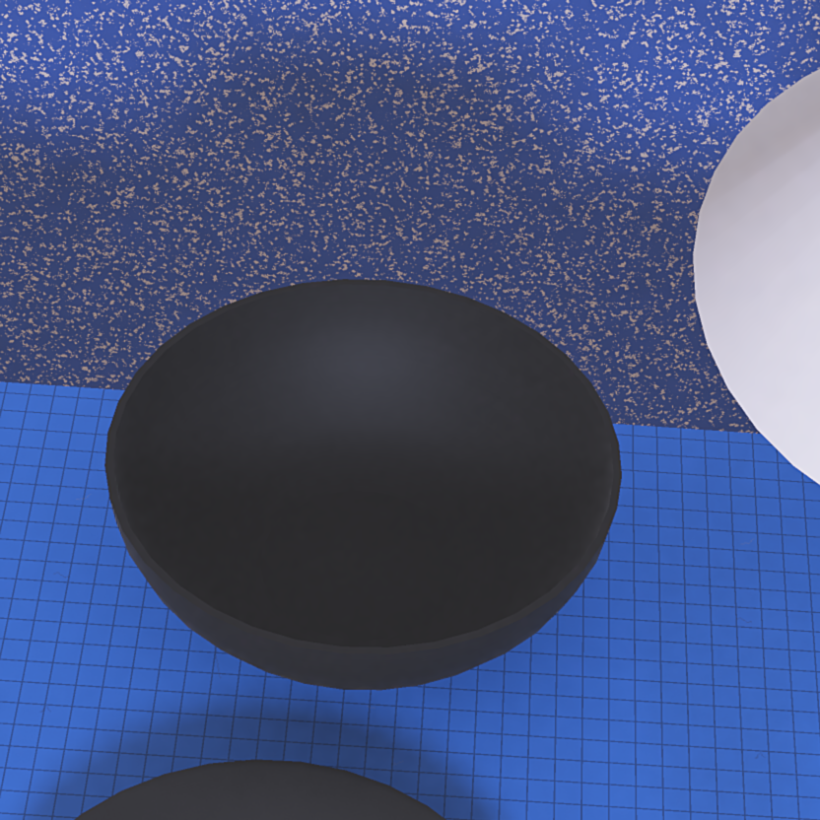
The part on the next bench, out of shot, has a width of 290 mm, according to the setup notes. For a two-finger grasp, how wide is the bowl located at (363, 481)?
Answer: 181 mm
